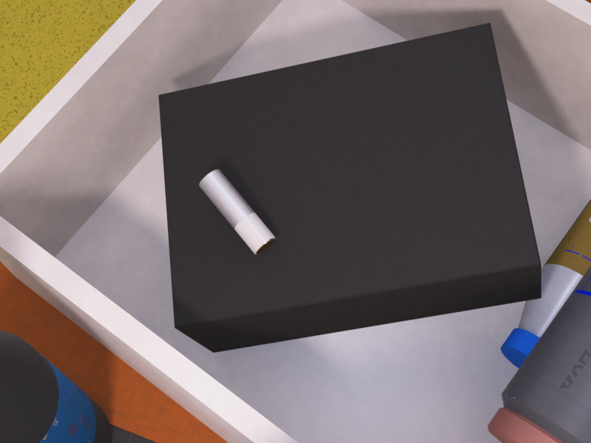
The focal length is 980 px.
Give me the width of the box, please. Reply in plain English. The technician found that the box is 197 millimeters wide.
197 millimeters wide.

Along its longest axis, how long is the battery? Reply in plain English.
52 millimeters.

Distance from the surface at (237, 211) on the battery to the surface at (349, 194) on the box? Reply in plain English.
Straight line: 62 millimeters.

